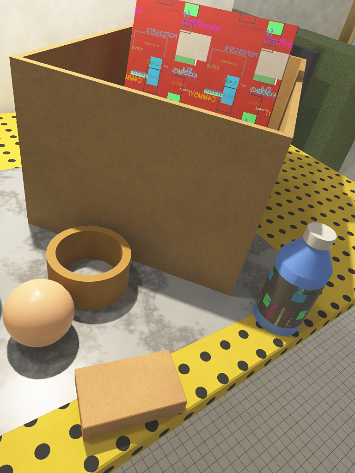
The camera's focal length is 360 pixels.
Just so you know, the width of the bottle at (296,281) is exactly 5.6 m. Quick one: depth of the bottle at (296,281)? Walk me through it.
5.6 m can't be right, so I'll go by the picture.
Real size ≈ 5.6 cm
Edges: (273, 266), (321, 290)
Size in the image = sqrt((321 - 273)^2 + (290 - 266)^2) = 54 px
Distance = focal length * real size / size in the image = 360 * 5.6 / 54 = 37.3 cm
